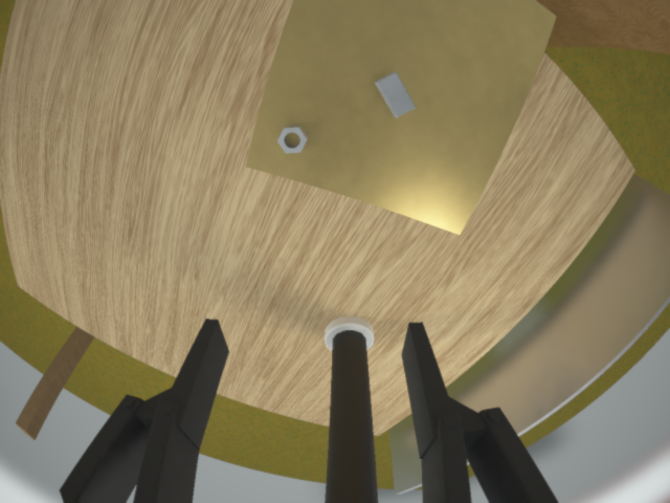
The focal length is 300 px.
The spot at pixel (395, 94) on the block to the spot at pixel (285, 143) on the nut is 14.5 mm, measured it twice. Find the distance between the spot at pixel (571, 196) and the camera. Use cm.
Close to 39.1 centimetres.
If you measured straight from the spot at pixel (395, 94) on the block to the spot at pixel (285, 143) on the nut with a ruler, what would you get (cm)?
Roughly 14.5 centimetres. The 14.5 mm figure must have the wrong number or unit.
